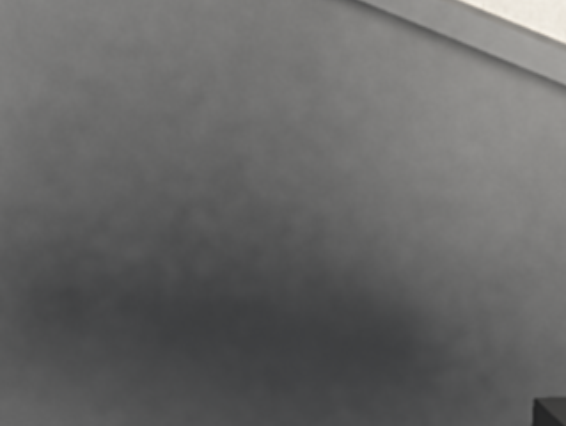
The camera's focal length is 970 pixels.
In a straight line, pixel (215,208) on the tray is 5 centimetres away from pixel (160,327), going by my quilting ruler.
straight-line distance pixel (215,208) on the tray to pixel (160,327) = 5 centimetres
